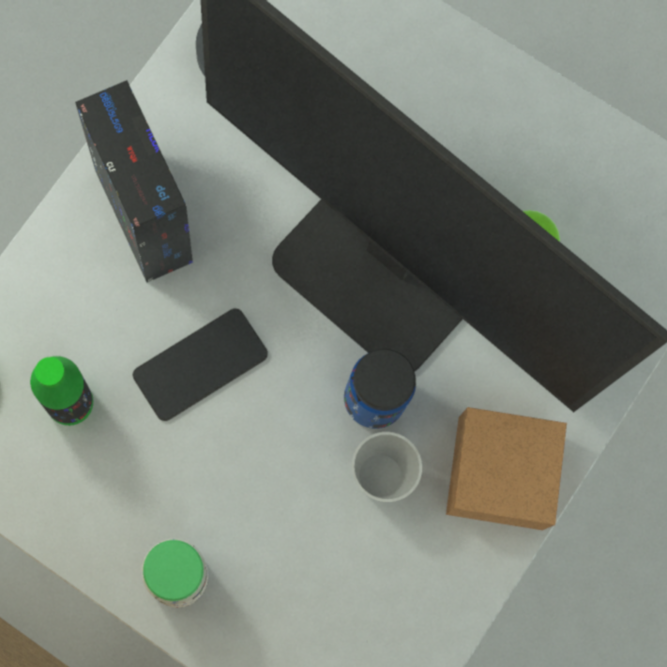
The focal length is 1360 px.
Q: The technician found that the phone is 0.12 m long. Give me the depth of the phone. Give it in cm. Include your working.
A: True span ≈ 12.0 cm, as given
Edge pixels: (145, 398), (254, 330)
Span in the image = √((254 - 145)² + (398 - 330)²) = 128 px
Distance from the camera = focal length · true span / span in the image = 1360 · 12.0 / 128 = 127.5 cm
